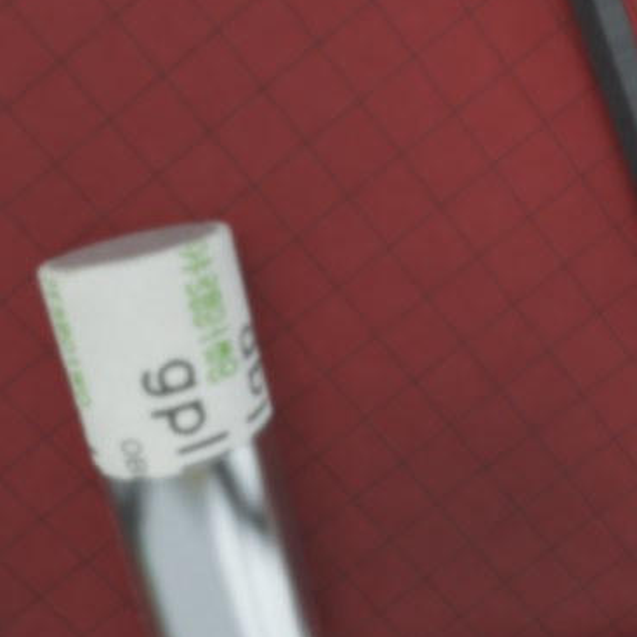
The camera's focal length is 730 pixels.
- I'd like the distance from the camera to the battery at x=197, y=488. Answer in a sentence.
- Its depth is about 3.1 in.
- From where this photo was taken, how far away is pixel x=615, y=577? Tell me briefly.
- Looks like 4.4 in.
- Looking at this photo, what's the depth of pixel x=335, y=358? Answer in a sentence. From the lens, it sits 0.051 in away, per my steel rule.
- About 3.9 in, going by the photo. Is 0.051 in a typo?
